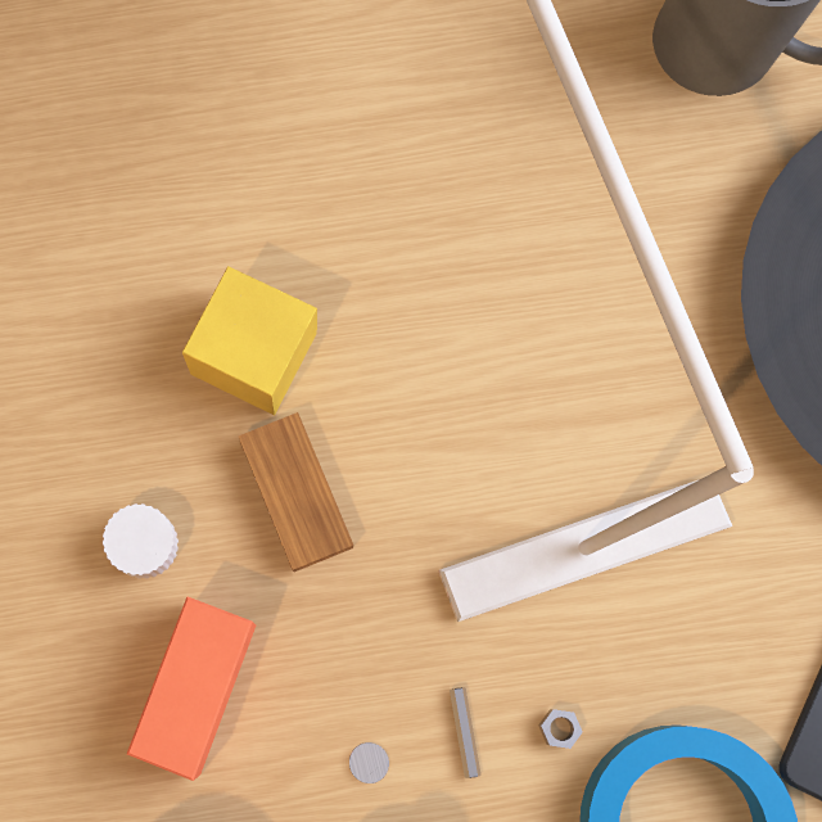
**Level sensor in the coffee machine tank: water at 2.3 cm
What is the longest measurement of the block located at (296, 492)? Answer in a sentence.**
Along its longest axis, the block located at (296, 492) measures 8.2 cm.

